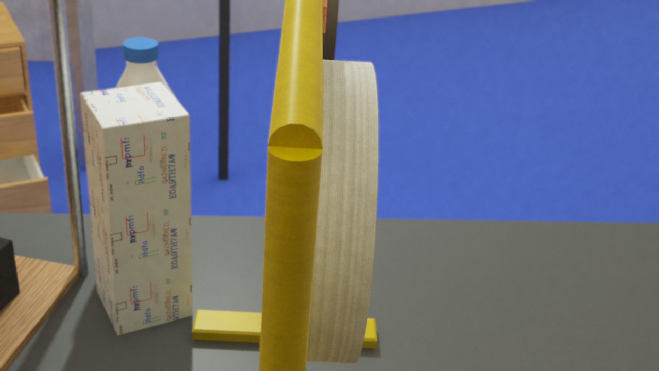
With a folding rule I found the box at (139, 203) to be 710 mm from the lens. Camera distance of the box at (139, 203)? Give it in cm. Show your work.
Depth = 71.0 cm, as given
No estimate is needed, so the answer is 71.0 cm.
